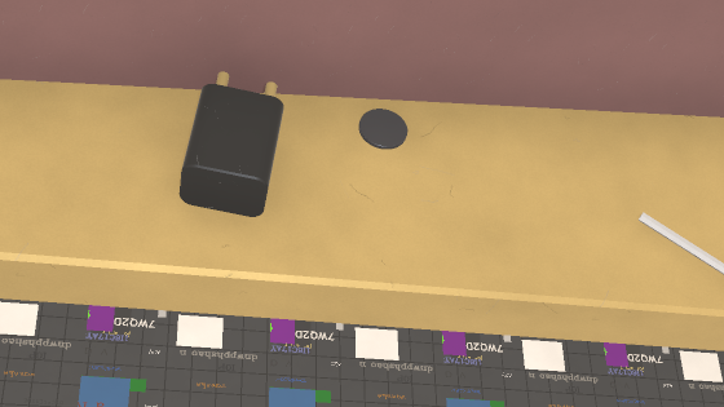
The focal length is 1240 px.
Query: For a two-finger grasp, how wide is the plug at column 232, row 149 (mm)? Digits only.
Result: 31
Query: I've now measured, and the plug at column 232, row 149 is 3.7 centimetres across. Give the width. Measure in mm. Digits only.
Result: 37
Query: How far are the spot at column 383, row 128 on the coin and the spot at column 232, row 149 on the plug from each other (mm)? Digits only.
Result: 89
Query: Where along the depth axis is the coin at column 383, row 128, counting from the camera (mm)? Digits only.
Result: 593
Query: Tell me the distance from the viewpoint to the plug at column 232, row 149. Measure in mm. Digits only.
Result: 533
